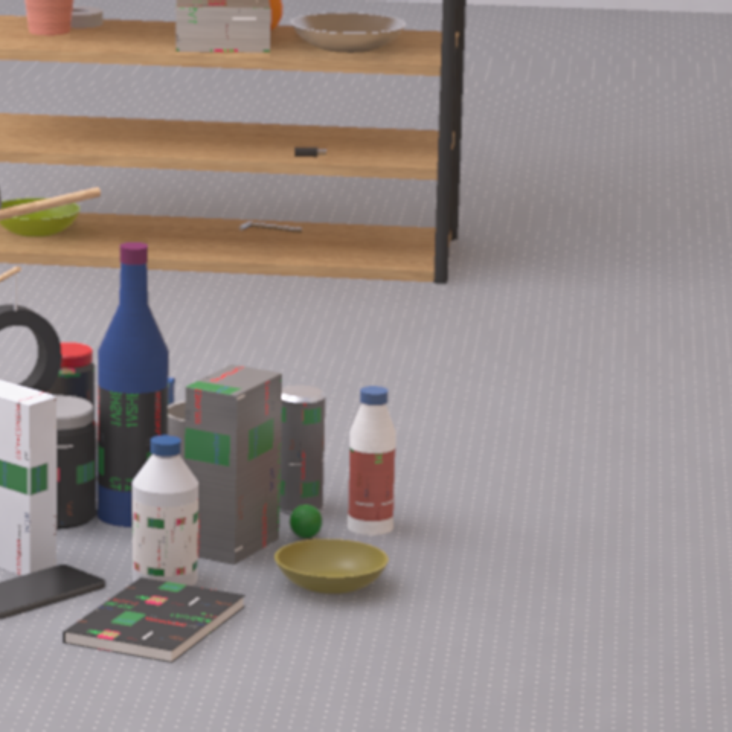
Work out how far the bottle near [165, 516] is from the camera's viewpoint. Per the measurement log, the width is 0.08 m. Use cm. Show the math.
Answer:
Actual size ~ 8.0 cm (given)
Edges: (133, 510), (197, 510)
Apparent size = 197 - 133 = 64 px
Focal length ~ 3300 px
Depth = focal length * actual size / apparent size = 3300 * 8.0 / 64 = 412.5 cm
